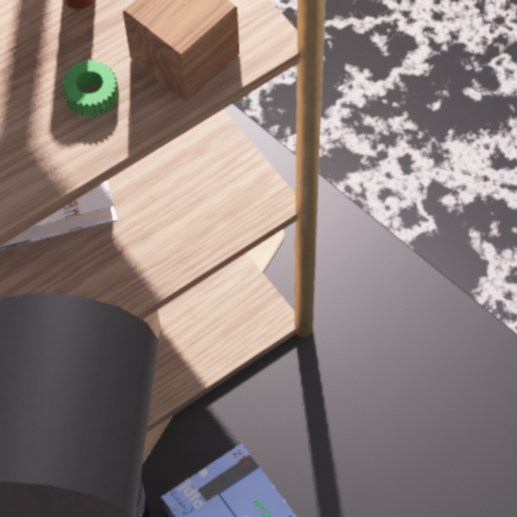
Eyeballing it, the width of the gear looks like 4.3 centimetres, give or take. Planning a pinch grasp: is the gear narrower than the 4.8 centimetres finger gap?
yep
